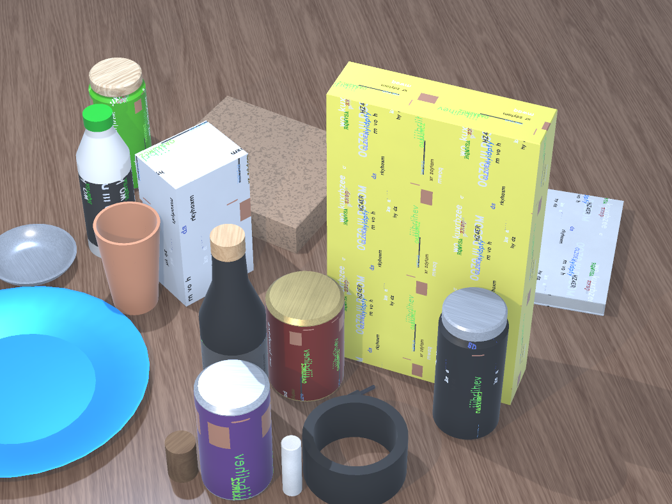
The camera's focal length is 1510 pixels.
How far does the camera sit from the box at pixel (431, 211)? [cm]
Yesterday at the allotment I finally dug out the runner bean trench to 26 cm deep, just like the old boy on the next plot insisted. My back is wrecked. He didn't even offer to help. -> Approximately 133 cm
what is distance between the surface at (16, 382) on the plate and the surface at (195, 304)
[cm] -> Approximately 20 cm
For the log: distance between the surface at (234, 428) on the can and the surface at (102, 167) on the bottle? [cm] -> Approximately 36 cm
